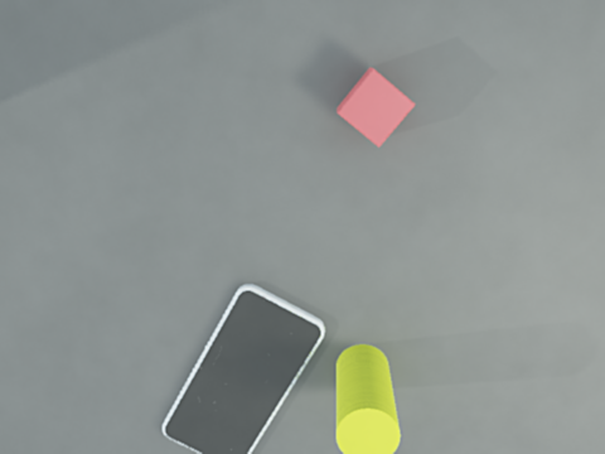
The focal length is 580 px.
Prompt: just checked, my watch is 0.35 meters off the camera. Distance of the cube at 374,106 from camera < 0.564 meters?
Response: yes

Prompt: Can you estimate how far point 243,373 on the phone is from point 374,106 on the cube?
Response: approx. 0.226 meters

